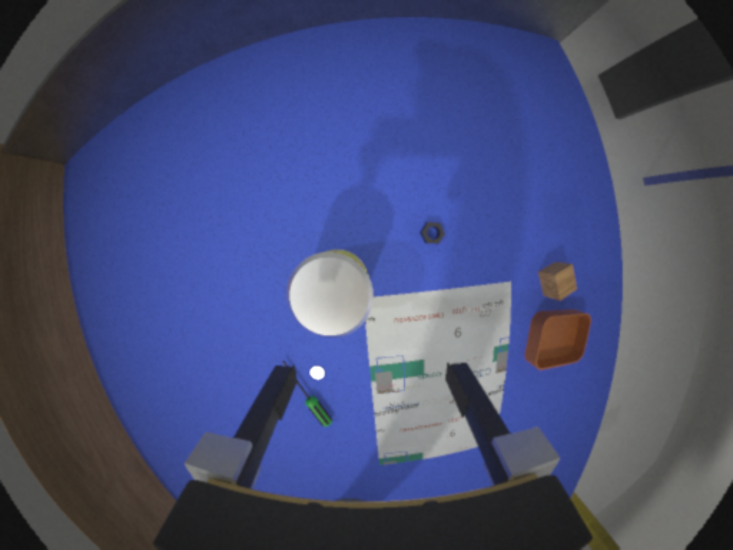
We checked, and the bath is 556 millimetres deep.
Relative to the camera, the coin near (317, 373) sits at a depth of 334 millimetres.
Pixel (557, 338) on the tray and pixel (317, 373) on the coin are 386 millimetres apart.
